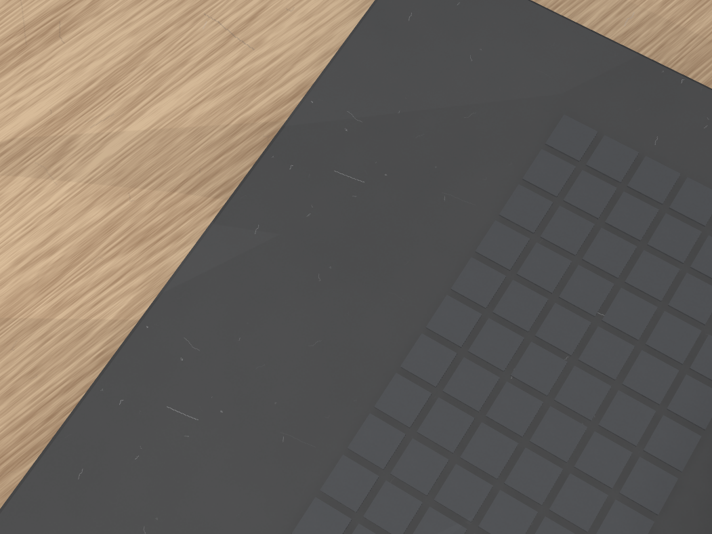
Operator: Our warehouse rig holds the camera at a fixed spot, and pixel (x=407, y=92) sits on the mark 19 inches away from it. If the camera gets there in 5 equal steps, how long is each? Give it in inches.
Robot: 3.8 inches
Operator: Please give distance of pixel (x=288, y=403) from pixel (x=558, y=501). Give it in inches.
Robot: 3.5 inches
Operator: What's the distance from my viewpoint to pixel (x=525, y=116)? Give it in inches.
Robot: 18.8 inches
